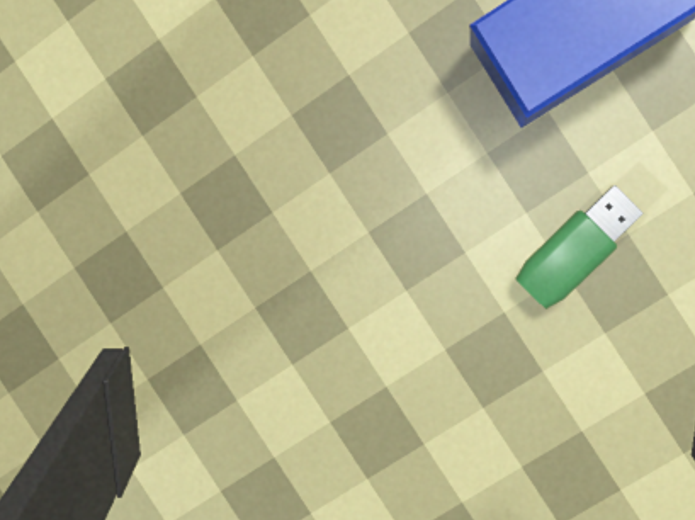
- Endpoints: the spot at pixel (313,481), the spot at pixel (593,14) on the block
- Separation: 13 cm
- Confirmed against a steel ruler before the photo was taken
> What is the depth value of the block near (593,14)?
~17.9 cm
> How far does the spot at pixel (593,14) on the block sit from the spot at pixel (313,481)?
13 cm
